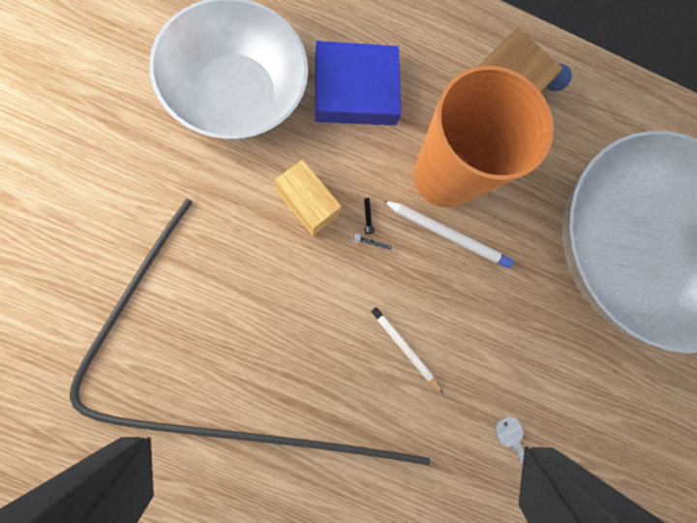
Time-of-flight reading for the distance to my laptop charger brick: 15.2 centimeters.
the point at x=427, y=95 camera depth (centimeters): 44.4
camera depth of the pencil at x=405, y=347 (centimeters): 39.2
